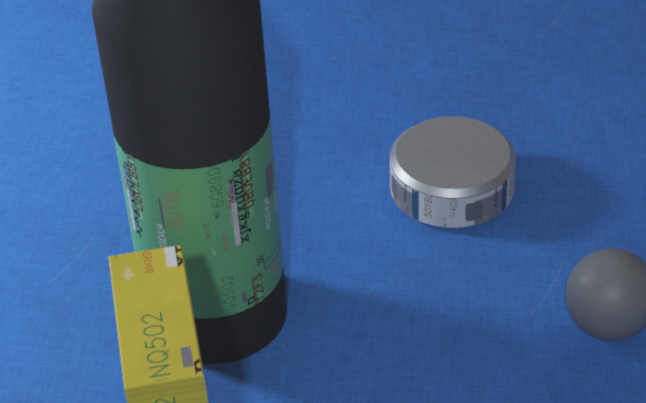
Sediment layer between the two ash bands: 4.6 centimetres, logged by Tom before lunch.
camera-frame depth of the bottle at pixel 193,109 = 80 centimetres
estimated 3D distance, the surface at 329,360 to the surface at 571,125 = 28 centimetres
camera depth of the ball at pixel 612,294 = 89 centimetres
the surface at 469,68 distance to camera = 114 centimetres
